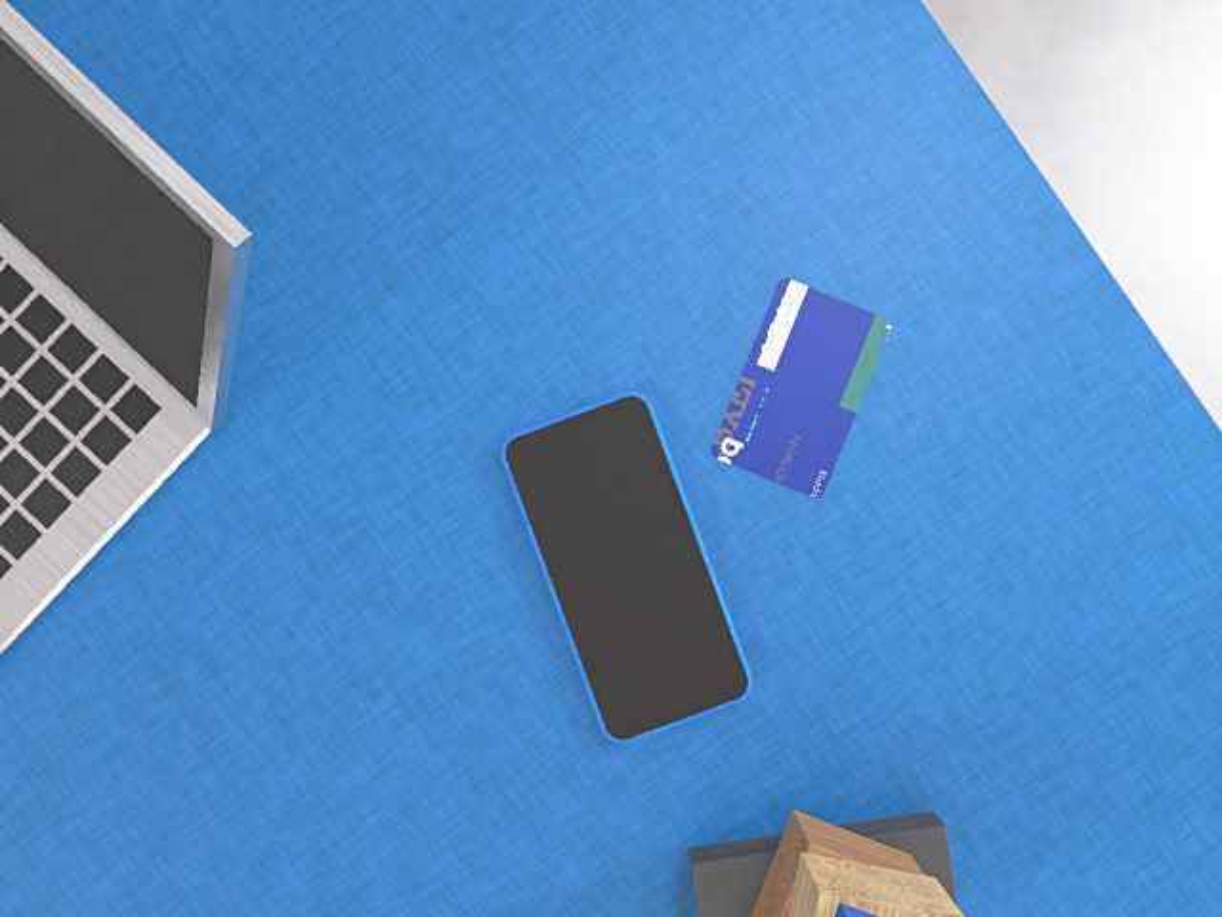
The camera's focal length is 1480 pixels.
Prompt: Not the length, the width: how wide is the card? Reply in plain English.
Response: The card has a width of 2.1 inches.

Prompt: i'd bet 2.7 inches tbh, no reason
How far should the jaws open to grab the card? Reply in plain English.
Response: Edge to edge, the card spans 2.1 inches.

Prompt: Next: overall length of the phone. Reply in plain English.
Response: The overall length of the phone works out to 5.7 inches.

